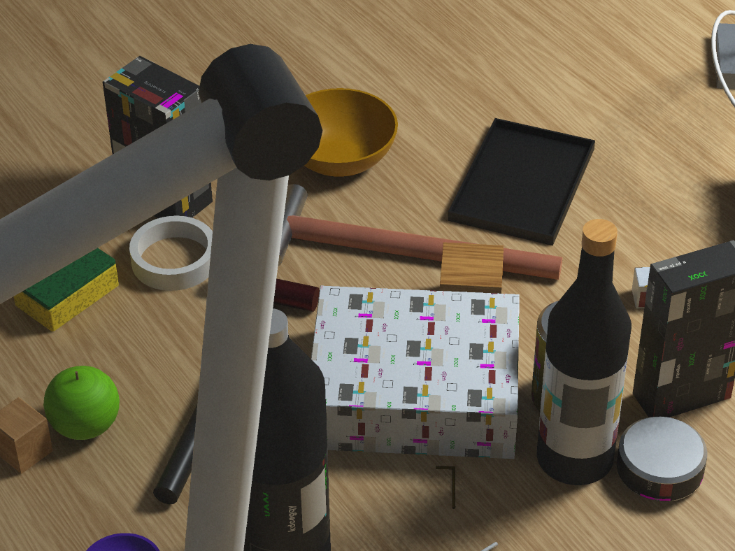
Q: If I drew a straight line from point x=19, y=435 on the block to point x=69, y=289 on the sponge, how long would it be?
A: 21.2 cm
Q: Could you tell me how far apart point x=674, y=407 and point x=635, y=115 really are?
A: 48 cm
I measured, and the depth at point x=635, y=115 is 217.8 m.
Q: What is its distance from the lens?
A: It looks closer to 217.8 cm, so I'd double-check that 217.8 m.
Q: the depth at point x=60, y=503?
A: 176 cm
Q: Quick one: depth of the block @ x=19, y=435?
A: 175.6 cm
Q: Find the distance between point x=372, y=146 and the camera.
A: 212.8 cm
